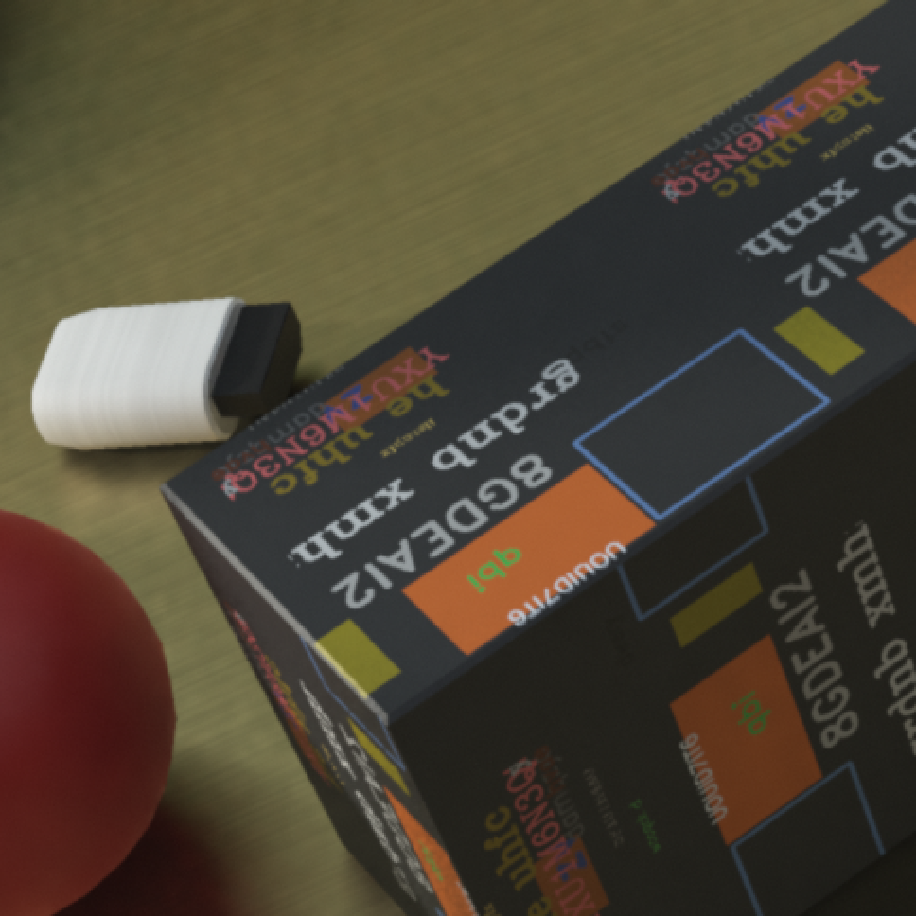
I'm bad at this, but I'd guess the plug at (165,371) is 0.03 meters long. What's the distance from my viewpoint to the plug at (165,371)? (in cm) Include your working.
Physical size ~ 4.3 cm
Endpoints: (36, 381), (295, 364)
Apparent size = sqrt((295 - 36)**2 + (381 - 364)**2) = 260 px
Focal length ~ 3910 px
Distance = focal length * physical size / apparent size = 3910 * 4.3 / 260 = 64.7 cm
